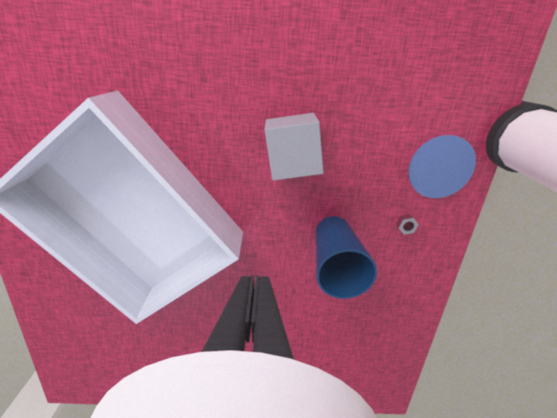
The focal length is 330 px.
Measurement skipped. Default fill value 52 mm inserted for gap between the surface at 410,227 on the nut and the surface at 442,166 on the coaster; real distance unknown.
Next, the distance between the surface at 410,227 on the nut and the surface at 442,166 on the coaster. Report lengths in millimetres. 99
